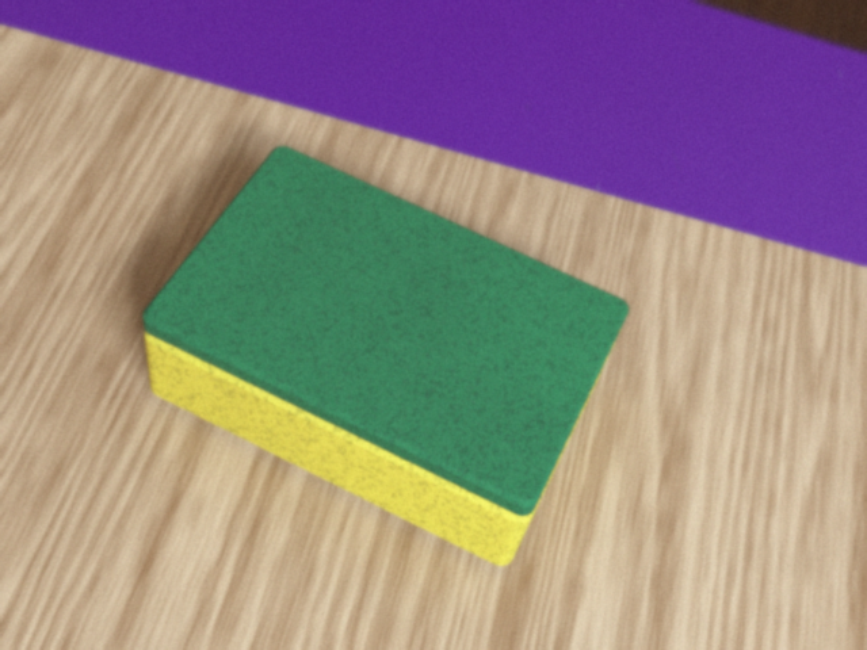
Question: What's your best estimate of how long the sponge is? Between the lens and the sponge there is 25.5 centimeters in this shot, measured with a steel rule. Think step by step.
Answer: Depth = 25.5 cm (as stated)
Endpoints: (192, 249), (570, 437)
Span in the image = √((570 - 192)² + (437 - 249)²) = 422 px
Focal length ≈ 1210 px
Actual span = depth × span in the image / focal length = 25.5 × 422 / 1210 = 8.9 cm
